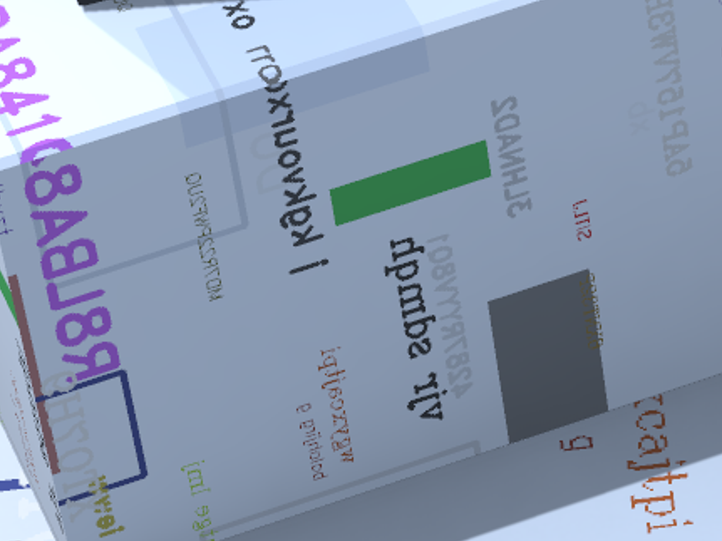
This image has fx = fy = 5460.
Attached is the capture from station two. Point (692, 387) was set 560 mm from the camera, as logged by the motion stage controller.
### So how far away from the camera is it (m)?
That's given as 0.56 m.

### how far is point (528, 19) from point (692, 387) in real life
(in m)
0.054 m

